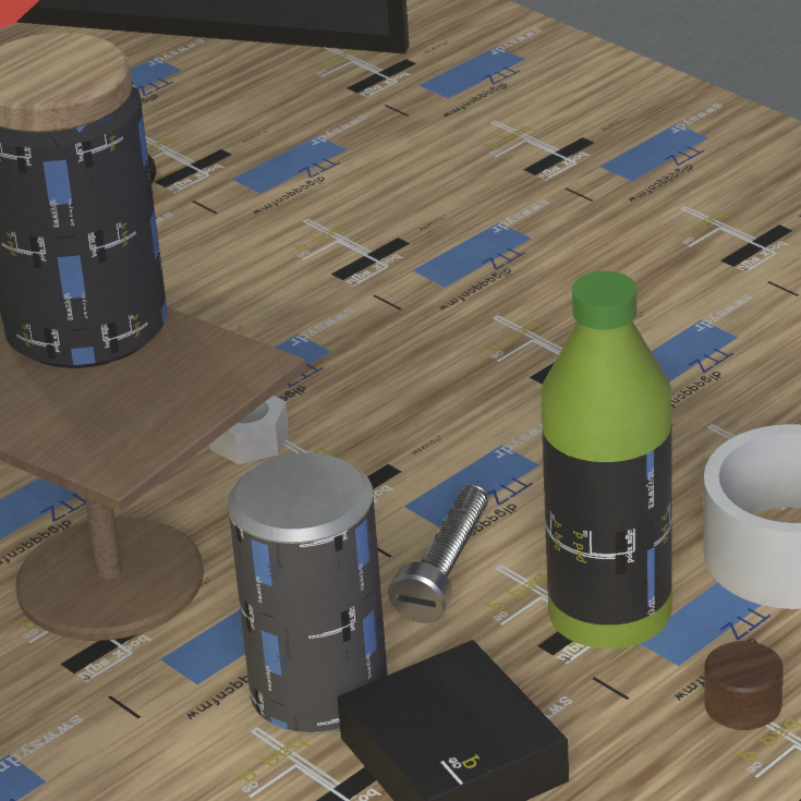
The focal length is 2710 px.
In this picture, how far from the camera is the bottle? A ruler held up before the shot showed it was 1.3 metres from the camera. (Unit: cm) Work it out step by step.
Depth = 130.0 cm (as stated)
There's nothing to calculate: the depth is 130.0 cm.
